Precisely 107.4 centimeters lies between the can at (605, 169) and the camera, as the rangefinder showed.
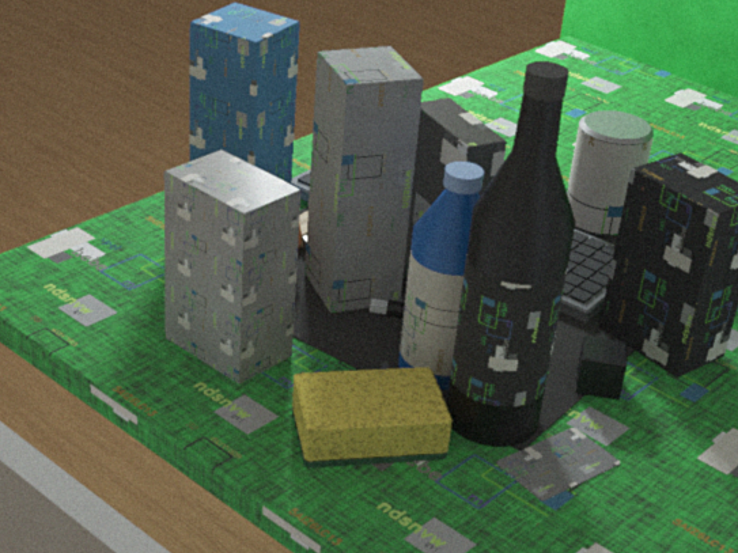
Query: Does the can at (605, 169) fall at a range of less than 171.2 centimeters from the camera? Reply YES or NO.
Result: YES
